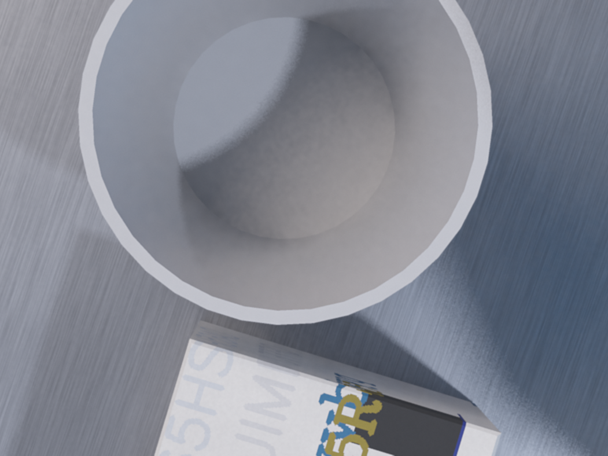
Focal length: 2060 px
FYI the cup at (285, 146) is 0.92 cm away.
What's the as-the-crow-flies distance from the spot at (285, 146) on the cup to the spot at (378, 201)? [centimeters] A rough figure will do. 3 cm.
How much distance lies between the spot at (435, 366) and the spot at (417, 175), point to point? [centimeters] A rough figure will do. 6 cm.
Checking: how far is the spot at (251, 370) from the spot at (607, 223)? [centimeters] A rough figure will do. 12 cm.
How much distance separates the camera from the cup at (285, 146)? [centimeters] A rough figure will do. It looks closer to 52 cm, so I'd double-check that 0.92 cm.
